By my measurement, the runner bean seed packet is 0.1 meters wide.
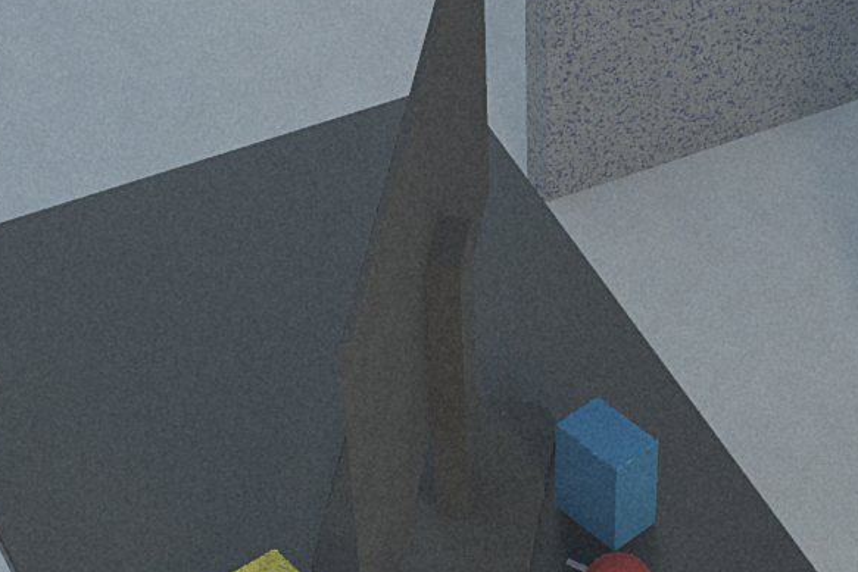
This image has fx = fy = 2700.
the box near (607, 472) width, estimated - 0.08 meters
